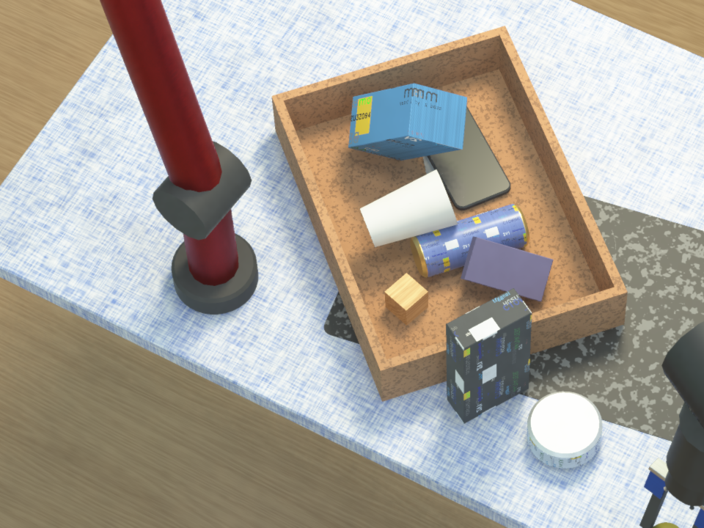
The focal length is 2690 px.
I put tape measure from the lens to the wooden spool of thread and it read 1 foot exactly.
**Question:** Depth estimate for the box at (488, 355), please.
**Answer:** Around 9.8 feet

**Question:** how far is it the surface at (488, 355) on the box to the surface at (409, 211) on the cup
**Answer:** Around 0.8 feet

